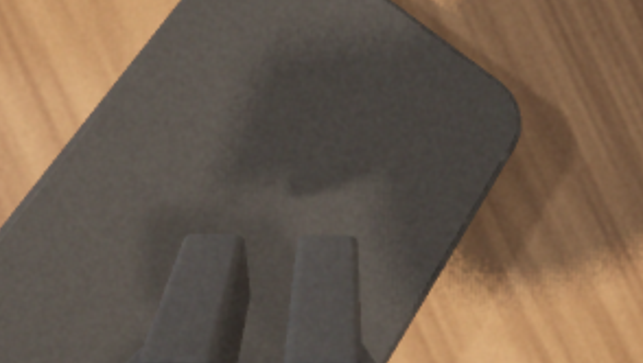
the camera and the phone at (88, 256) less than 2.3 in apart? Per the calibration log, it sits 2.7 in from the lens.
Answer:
Nope.
